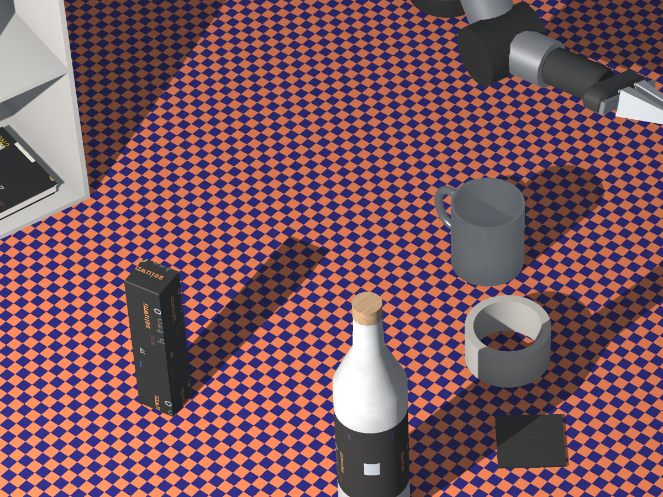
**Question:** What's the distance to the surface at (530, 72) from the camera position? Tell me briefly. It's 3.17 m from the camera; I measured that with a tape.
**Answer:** Using the given value, 3.17 m.

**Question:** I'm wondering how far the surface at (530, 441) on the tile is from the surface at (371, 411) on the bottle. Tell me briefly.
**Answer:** Straight line: 0.27 m.

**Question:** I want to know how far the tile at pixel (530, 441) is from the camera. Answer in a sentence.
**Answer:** It's 2.93 m away.

